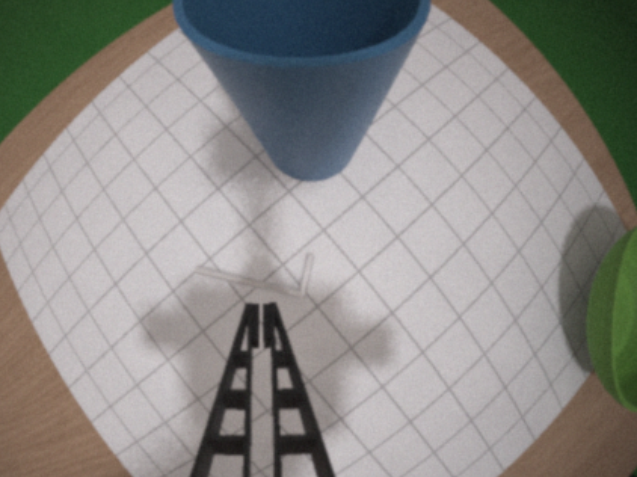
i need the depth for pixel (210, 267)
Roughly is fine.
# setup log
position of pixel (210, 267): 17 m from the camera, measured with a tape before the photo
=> Roughly 17 cm. The 17 m figure must have the wrong number or unit.
